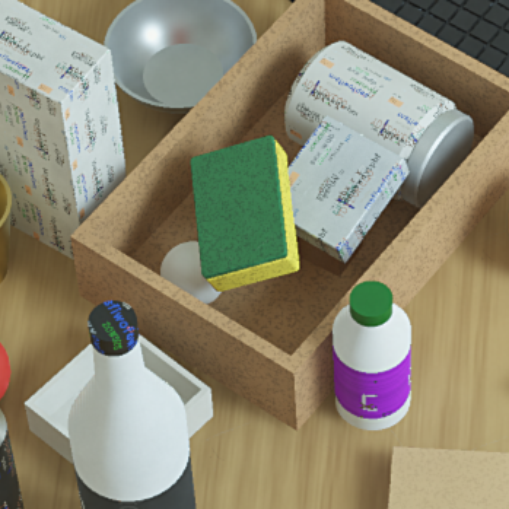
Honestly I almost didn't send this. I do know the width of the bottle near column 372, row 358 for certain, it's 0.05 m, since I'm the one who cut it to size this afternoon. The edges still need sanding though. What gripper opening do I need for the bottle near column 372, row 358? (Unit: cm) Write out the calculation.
True span ≈ 5.0 cm, as given
Answer: 5.0 cm
